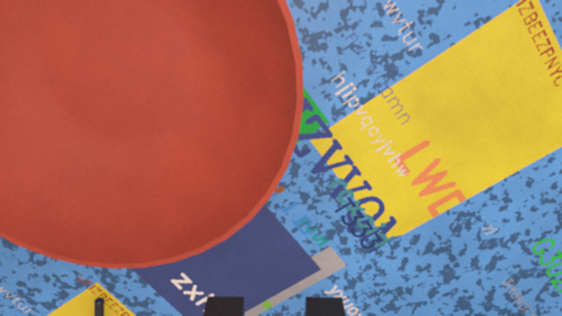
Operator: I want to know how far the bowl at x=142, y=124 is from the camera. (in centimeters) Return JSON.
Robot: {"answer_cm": 23.2}
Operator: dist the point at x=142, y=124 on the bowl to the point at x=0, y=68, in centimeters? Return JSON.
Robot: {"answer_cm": 7.5}
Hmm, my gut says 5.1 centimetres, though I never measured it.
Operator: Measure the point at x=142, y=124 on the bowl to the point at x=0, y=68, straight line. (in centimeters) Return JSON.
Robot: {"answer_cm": 7.5}
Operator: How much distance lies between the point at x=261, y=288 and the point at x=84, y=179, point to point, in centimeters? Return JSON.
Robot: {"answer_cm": 13.4}
